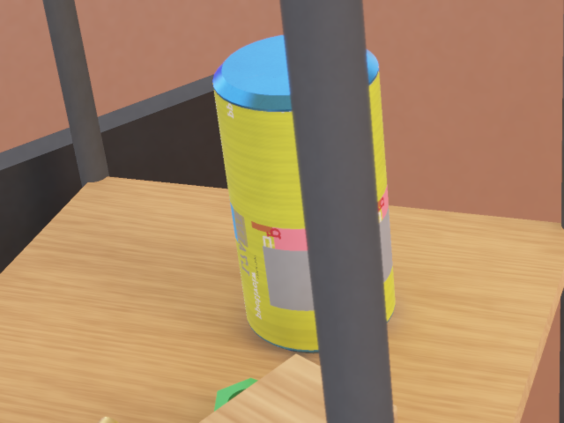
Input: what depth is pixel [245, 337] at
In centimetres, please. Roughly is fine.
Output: 56 centimetres
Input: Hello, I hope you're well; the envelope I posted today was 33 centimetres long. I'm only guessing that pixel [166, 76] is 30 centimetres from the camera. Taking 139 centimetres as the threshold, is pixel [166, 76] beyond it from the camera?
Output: yes
